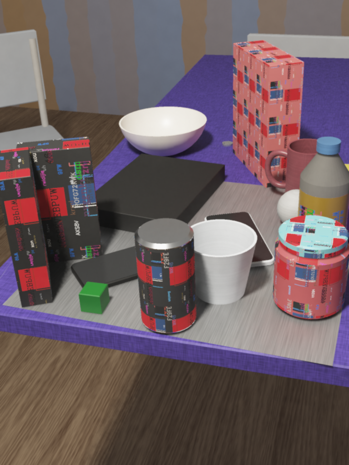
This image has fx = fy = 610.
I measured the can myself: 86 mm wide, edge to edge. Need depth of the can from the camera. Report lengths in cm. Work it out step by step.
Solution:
Real size = 8.6 cm (your figure)
Edge pixels: (138, 276), (194, 275)
Size in pixels = √((194 - 138)² + (276 - 275)²) = 56 px
Depth = focal length × real size / size in pixels = 610 × 8.6 / 56 = 93.7 cm
